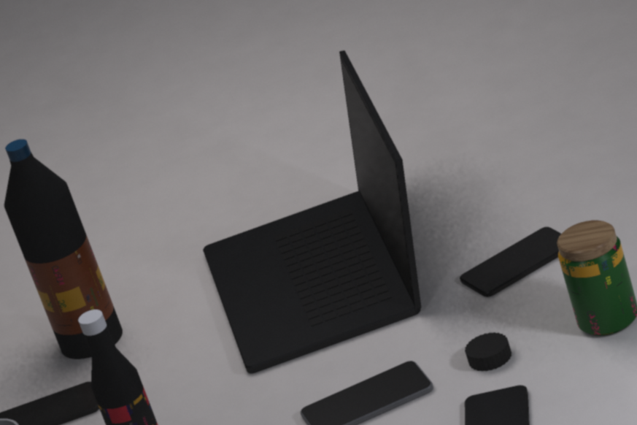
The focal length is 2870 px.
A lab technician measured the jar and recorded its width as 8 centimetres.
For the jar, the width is 8 centimetres.
